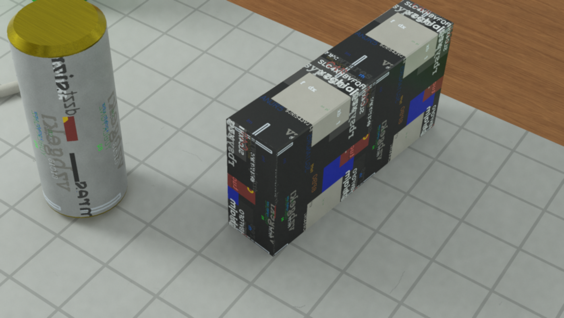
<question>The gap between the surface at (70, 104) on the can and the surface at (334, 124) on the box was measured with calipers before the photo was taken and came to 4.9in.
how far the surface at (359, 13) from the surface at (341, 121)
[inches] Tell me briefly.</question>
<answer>I get 54.9in.</answer>
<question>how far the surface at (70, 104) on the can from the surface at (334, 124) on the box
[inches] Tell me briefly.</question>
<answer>I get 4.9in.</answer>
